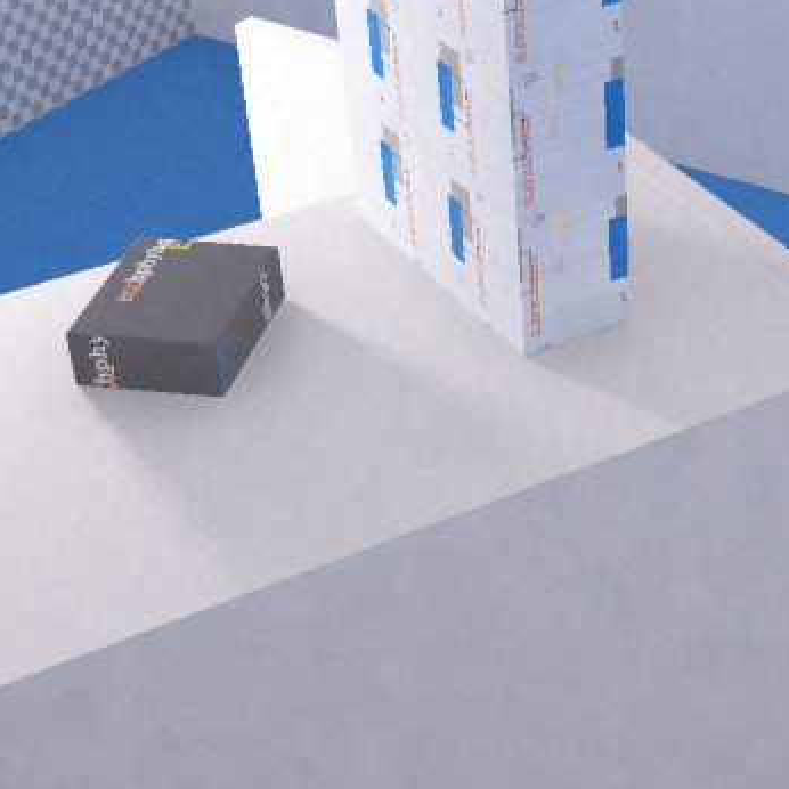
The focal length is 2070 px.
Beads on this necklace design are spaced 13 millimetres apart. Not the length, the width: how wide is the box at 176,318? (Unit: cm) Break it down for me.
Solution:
Distance from the camera ≈ 92.2 cm
Endpoints: (85, 308), (267, 323)
Apparent span = √((267 - 85)² + (323 - 308)²) = 183 px
Actual span = distance from the camera × apparent span / focal length = 92.2 × 183 / 2070 = 8.2 cm
